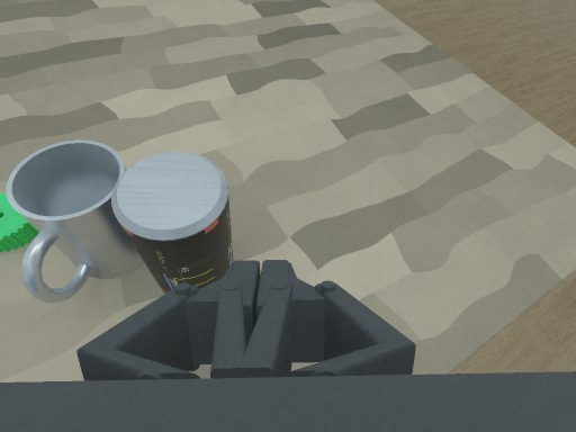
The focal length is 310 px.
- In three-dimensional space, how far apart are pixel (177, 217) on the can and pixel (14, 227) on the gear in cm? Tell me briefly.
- Roughly 19.6 cm.
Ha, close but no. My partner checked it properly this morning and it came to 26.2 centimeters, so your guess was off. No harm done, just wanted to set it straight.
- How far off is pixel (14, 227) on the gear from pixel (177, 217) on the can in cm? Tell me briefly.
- That's given as 26.2 cm.
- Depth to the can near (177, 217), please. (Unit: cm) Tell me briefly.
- 22.7 cm from the camera.
